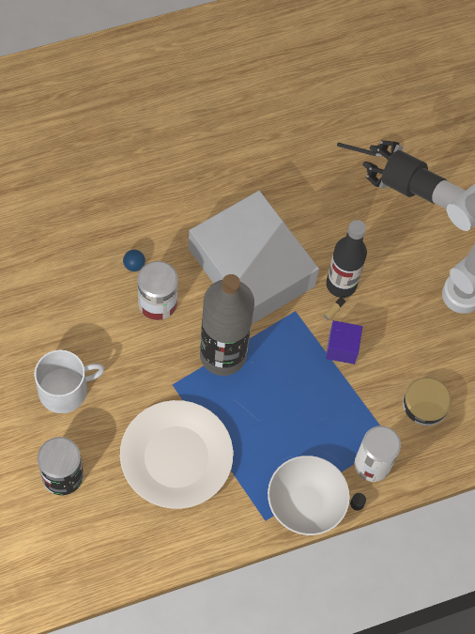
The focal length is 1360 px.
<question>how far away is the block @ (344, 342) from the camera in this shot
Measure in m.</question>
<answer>2.51 m</answer>
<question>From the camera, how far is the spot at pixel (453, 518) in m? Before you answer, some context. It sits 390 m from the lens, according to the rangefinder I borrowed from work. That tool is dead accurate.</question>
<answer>That 390 m doesn't fit this picture. I'd estimate 3.13 m.</answer>
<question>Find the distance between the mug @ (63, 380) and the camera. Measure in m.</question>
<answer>2.51 m</answer>
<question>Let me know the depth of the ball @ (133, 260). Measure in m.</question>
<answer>2.58 m</answer>
